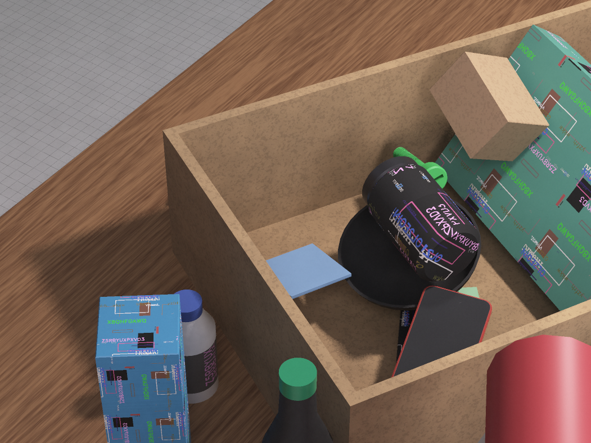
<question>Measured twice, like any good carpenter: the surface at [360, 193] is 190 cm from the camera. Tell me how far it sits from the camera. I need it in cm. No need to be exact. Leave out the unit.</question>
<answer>190</answer>
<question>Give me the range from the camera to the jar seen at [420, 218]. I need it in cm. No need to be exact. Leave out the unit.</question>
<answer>162</answer>
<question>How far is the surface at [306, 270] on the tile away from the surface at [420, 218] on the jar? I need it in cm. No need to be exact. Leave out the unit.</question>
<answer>16</answer>
